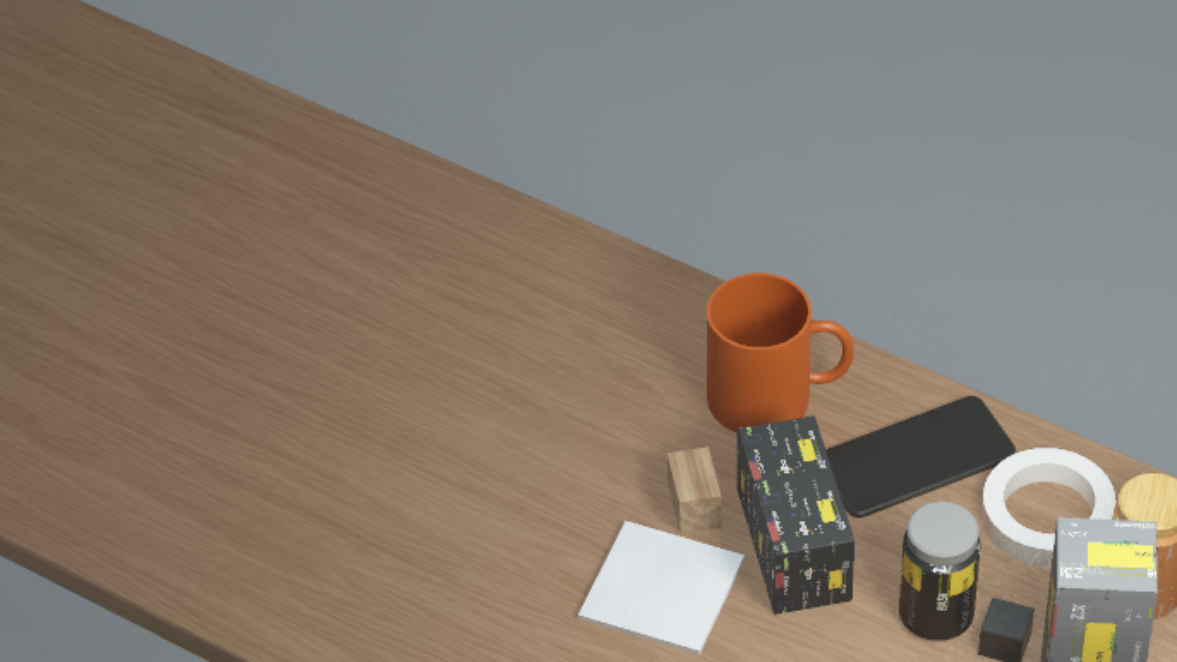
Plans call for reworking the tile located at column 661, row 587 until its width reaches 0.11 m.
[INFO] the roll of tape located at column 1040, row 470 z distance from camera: 2.88 m.
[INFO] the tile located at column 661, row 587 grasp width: 0.1 m.
